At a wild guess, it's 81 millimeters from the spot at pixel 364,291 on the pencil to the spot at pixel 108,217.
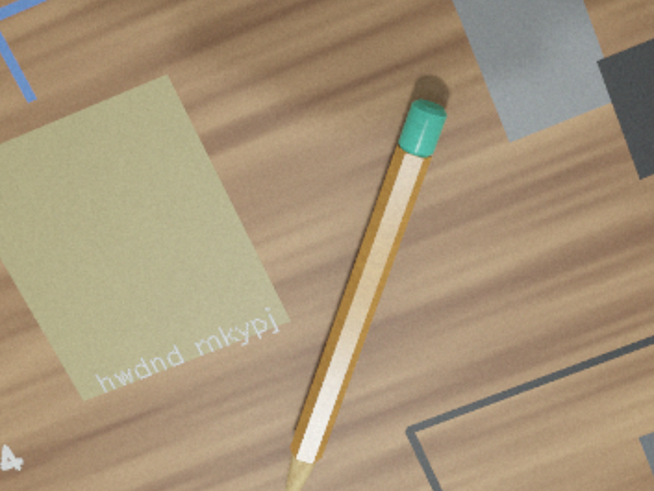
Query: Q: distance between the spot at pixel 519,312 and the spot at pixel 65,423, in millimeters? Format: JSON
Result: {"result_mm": 113}
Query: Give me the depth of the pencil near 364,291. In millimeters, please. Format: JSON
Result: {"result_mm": 225}
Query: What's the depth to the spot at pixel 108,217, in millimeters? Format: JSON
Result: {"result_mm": 231}
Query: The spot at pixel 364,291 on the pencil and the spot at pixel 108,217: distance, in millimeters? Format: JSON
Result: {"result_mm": 61}
